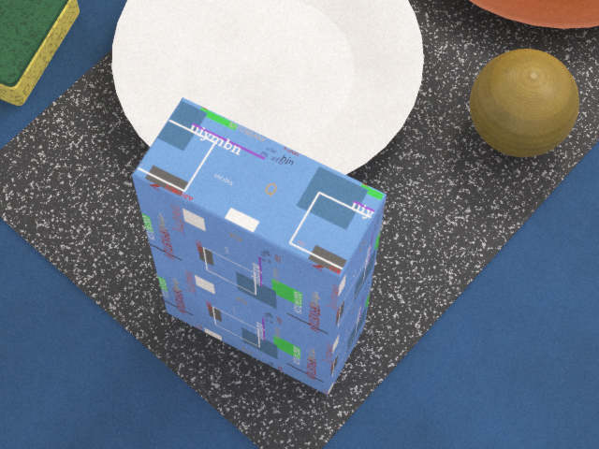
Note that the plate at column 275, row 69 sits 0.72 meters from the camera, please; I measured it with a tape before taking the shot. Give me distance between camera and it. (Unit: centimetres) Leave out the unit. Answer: 72
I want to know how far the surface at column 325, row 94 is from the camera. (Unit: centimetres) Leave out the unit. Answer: 71.4
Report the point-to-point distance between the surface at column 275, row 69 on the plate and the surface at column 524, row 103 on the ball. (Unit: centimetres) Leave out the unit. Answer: 14.7
